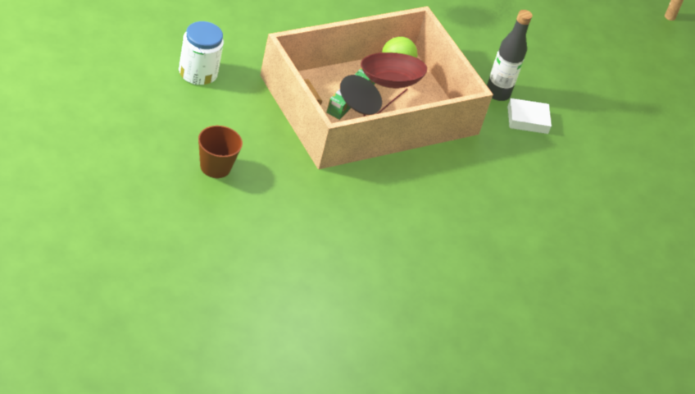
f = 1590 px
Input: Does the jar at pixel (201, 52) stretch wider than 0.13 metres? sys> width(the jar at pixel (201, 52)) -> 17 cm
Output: Yes
